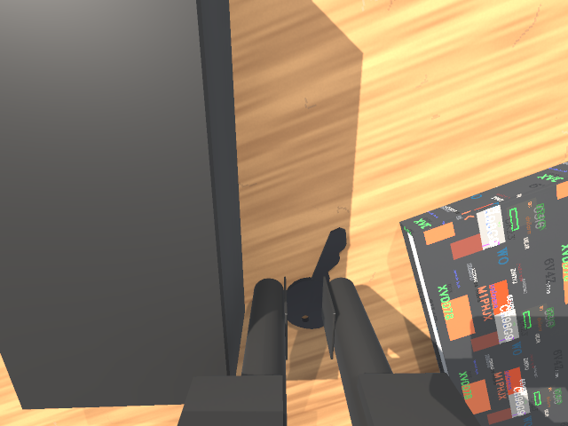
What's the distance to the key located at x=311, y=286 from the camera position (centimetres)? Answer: About 13.9 cm
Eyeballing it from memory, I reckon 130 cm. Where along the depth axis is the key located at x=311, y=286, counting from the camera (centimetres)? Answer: About 13.9 cm
